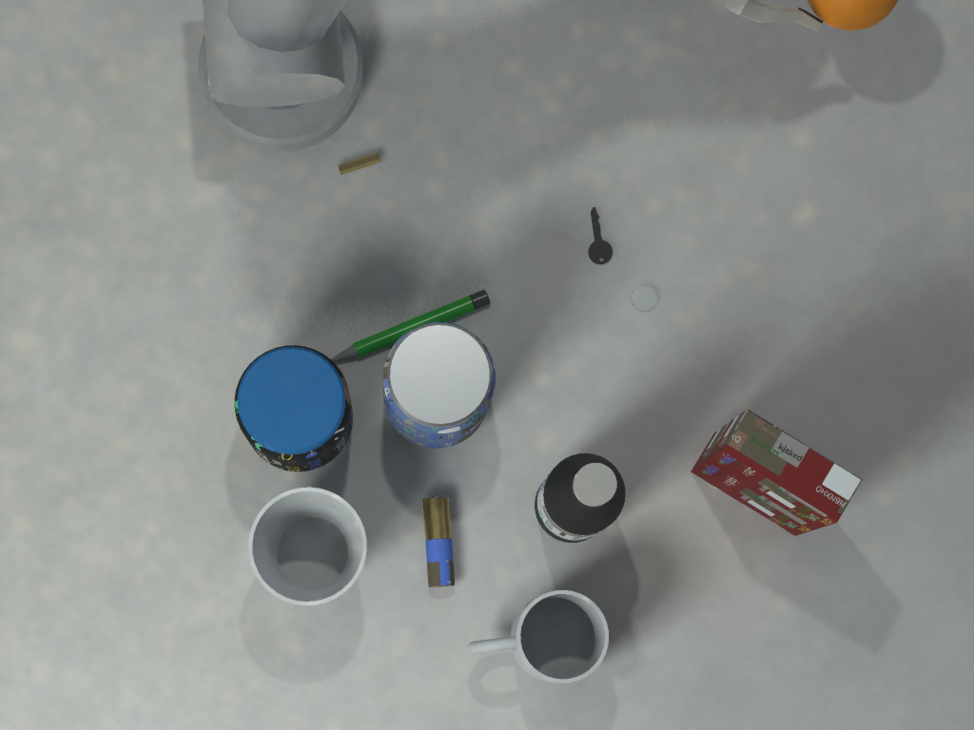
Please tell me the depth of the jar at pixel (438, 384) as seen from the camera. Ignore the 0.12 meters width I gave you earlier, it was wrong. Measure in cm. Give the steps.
True span ≈ 8.3 cm
Edges: (383, 385), (495, 385)
Span in pixels = 495 − 383 = 112 px
Focal length ≈ 2380 px
Distance = focal length × true span / span in pixels = 2380 × 8.3 / 112 = 176.4 cm
